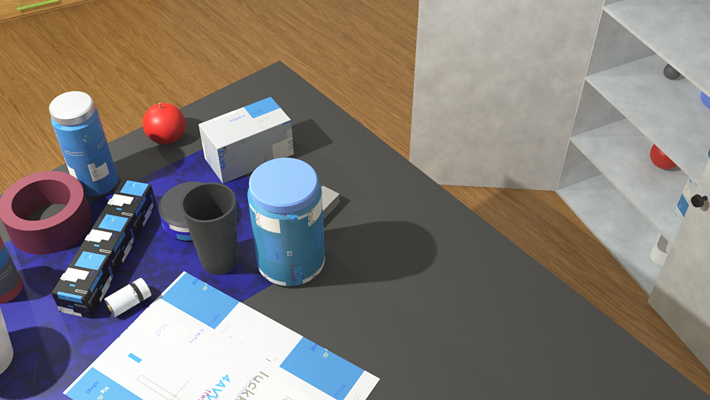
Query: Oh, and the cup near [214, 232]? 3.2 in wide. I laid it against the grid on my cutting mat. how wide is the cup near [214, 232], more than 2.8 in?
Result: yes
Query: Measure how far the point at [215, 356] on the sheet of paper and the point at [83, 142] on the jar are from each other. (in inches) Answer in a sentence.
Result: From the point at [215, 356] on the sheet of paper to the point at [83, 142] on the jar it is 18.7 in.
